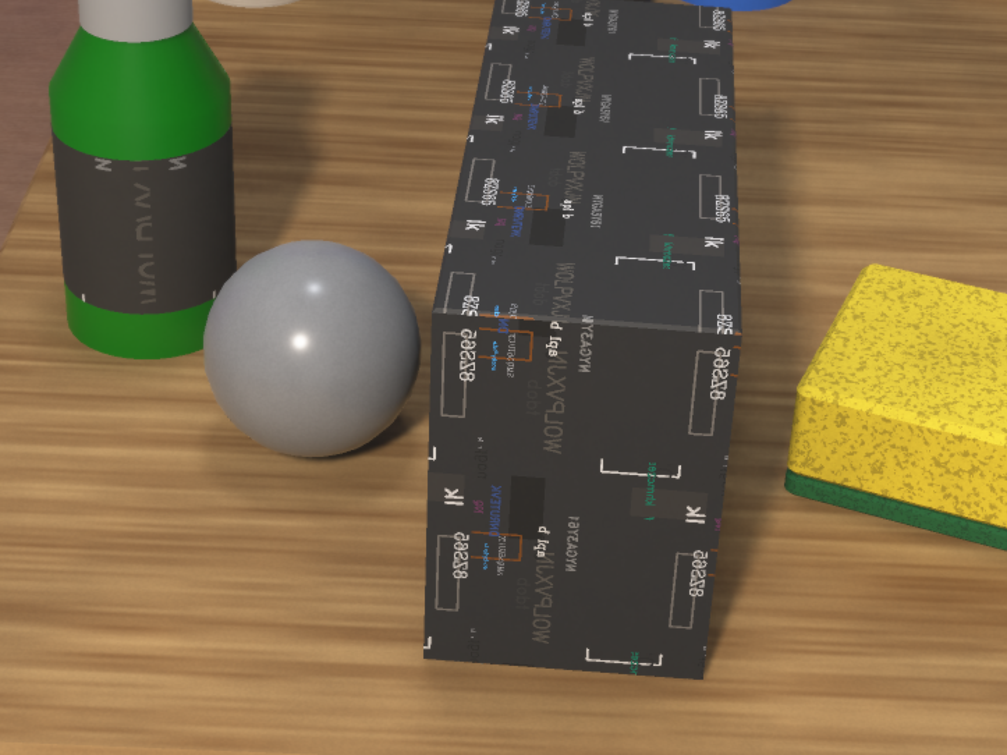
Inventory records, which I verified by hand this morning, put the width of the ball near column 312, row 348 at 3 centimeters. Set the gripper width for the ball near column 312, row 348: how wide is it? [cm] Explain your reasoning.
Real size = 3.0 cm, as given
No estimate is needed, so the answer is 3.0 cm.
